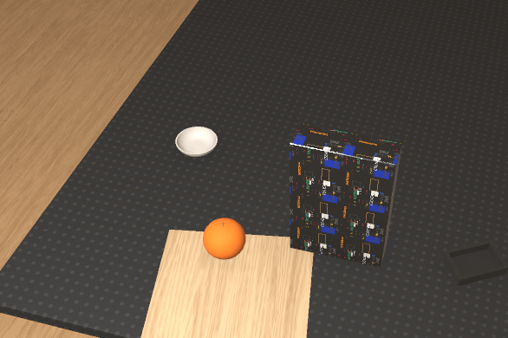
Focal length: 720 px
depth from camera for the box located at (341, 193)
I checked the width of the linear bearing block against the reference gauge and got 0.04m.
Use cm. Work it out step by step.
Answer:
Real size ≈ 18.5 cm
Edges: (289, 185), (392, 205)
Size in the image = √((392 - 289)² + (205 - 185)²) = 105 px
Depth = focal length × real size / size in the image = 720 × 18.5 / 105 = 126.9 cm
